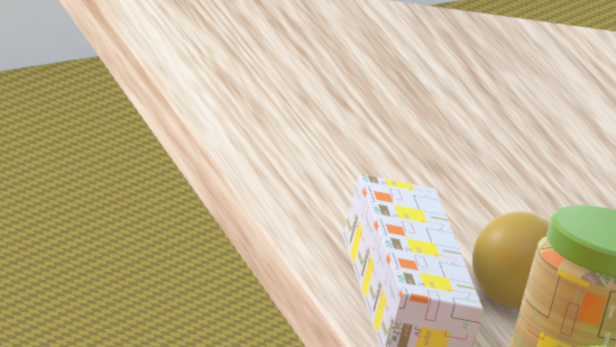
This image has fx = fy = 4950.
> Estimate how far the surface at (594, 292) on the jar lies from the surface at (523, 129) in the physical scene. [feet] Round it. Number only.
2
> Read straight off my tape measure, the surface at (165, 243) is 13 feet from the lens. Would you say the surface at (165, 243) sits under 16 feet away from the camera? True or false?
True.
